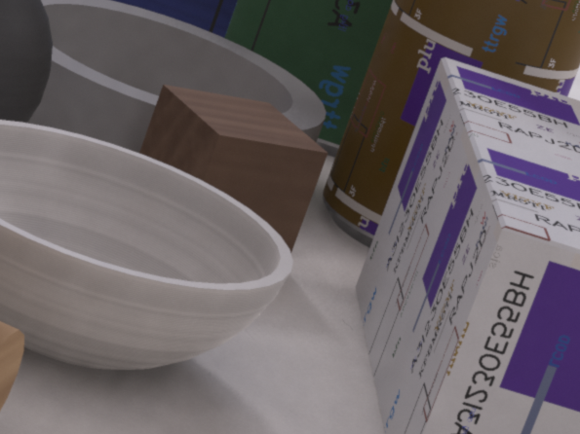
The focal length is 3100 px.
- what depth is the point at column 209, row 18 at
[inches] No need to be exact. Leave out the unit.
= 39
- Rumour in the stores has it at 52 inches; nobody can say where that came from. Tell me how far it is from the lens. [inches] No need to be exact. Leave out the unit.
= 39
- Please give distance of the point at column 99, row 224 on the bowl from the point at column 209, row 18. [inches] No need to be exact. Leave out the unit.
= 10
